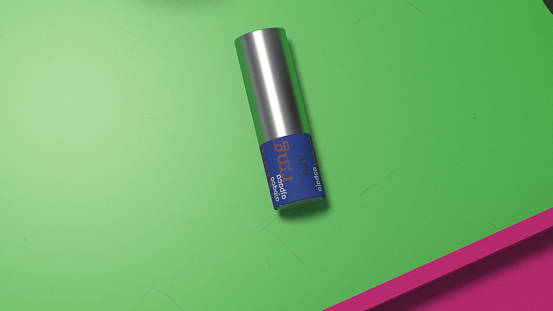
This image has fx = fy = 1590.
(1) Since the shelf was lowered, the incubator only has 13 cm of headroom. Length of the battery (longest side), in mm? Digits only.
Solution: 72
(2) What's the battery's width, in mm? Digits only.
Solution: 20
